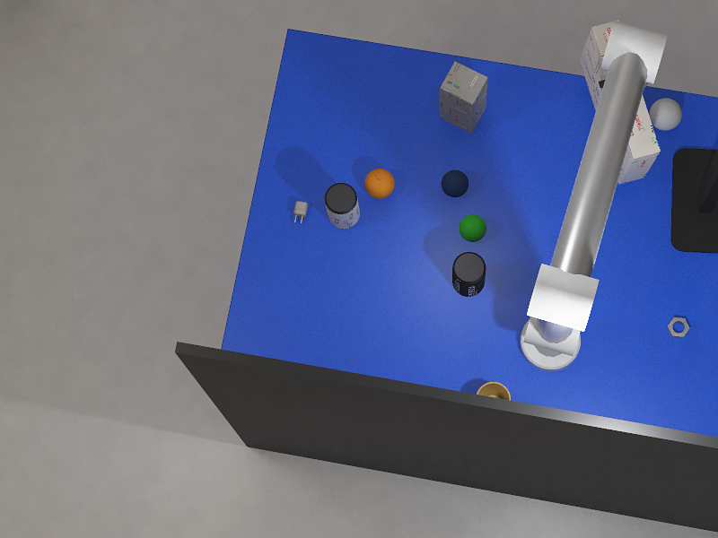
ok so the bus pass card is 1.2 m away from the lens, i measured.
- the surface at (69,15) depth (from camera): 4.69 m
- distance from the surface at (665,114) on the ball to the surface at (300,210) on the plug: 0.77 m
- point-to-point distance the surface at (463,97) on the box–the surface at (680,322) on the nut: 0.63 m
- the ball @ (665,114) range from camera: 3.68 m
